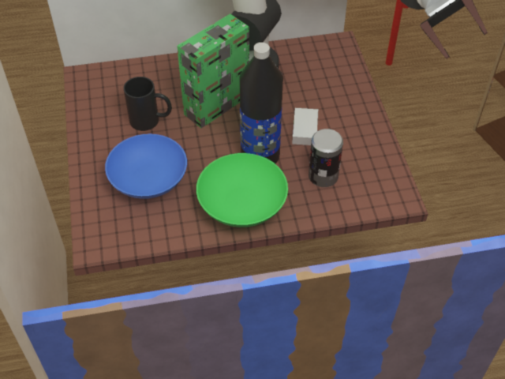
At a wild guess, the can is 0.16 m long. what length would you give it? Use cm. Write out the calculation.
Distance ≈ 160.8 cm
Edge pixels: (323, 187), (328, 129)
Span in pixels = √((328 - 323)² + (187 - 129)²) = 58 px
Focal length ≈ 760 px
True span = distance · span in pixels / focal length = 160.8 · 58 / 760 = 12.3 cm
